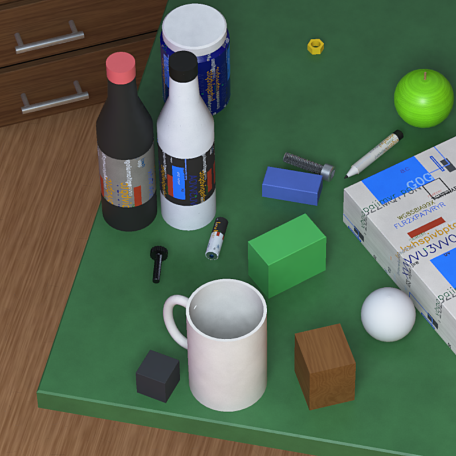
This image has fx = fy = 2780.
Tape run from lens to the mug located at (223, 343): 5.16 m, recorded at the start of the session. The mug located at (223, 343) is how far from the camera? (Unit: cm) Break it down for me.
Distance = 516.0 cm (your figure)
There's nothing to calculate: the depth is 516.0 cm.
